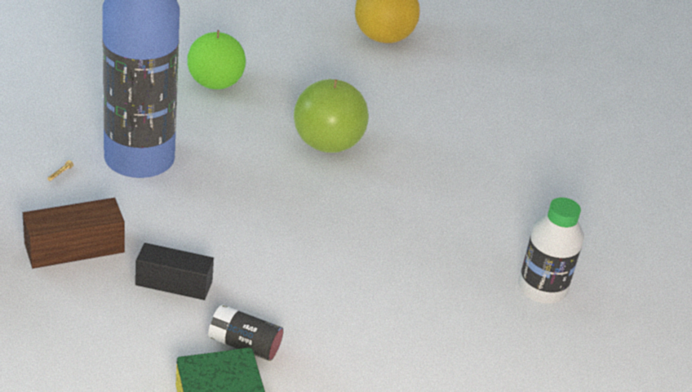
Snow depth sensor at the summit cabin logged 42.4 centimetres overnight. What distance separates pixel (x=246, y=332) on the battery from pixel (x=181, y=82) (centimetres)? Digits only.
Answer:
43.7
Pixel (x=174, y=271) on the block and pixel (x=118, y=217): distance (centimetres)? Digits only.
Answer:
8.4
